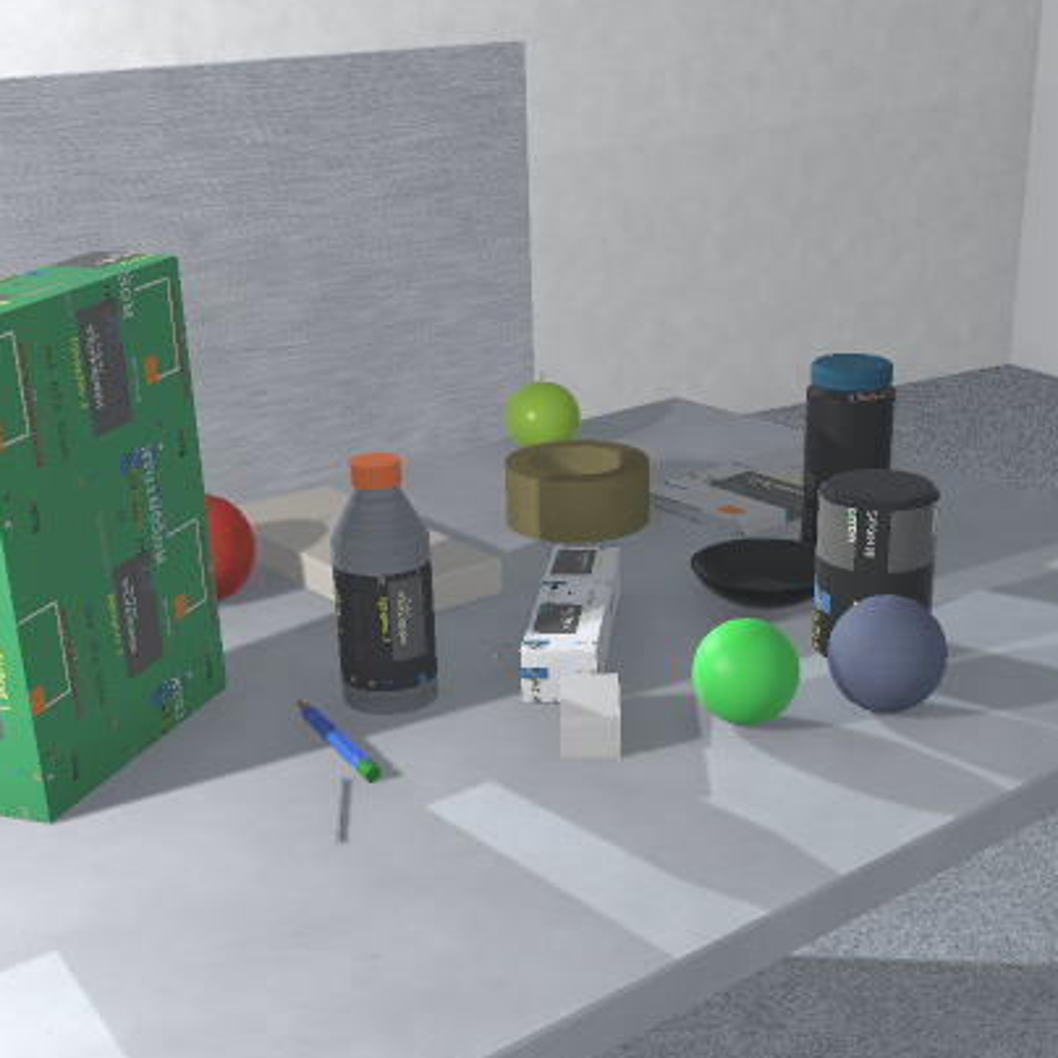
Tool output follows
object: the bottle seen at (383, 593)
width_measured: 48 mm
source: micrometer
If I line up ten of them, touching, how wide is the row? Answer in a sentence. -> That comes to 480 mm.
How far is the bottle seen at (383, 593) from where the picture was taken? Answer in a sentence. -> In camera coordinates, the bottle seen at (383, 593) has a depth of 863 mm.
